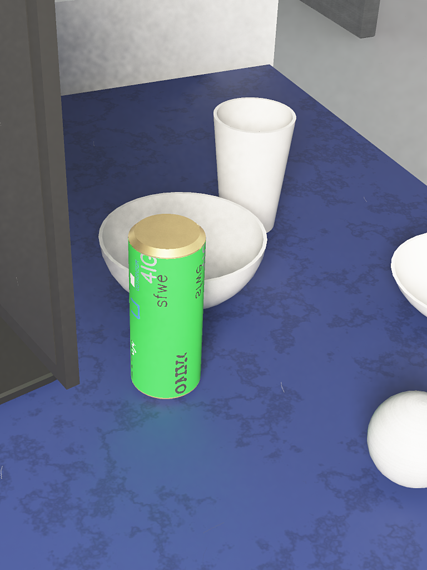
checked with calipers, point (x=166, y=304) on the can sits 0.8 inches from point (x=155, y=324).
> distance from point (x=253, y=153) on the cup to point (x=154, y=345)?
approx. 9.5 inches
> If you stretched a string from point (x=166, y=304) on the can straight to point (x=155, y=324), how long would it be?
0.8 inches
